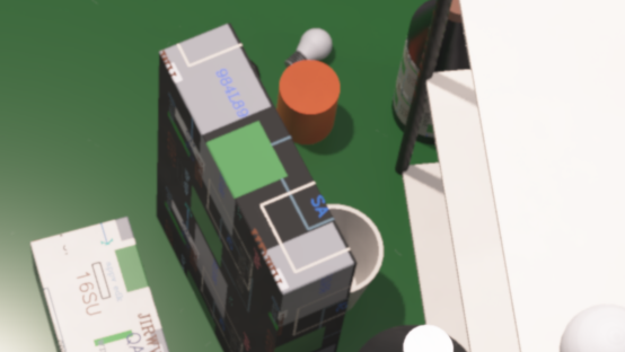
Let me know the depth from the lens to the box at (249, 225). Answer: about 1.5 m
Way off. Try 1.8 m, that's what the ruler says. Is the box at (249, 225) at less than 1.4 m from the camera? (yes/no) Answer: no
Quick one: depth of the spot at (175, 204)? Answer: about 2.1 m
